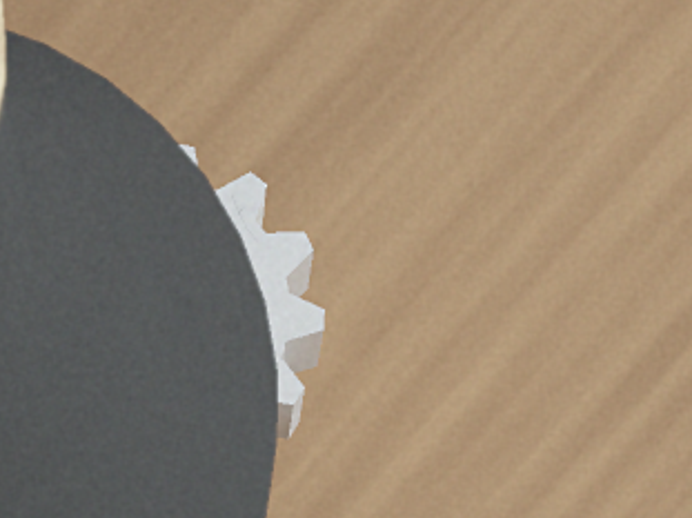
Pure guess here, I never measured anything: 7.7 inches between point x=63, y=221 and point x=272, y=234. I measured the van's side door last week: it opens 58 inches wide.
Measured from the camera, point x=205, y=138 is 25.2 inches away.
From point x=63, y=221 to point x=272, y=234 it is 8.7 inches.
